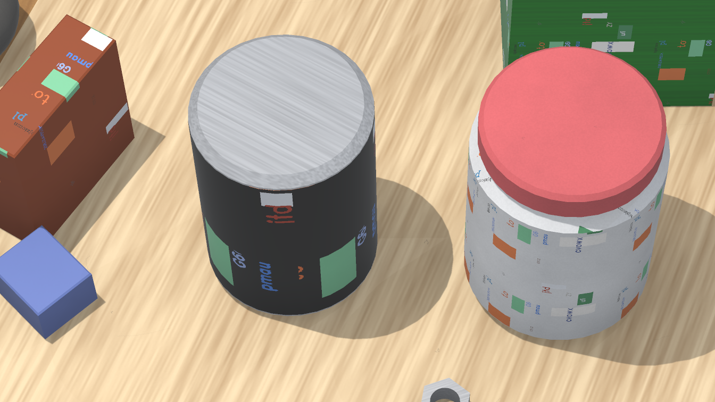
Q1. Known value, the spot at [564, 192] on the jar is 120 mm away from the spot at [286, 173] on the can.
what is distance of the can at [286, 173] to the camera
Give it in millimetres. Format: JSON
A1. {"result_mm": 936}

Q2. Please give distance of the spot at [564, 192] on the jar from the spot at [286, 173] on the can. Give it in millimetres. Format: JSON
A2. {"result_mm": 120}

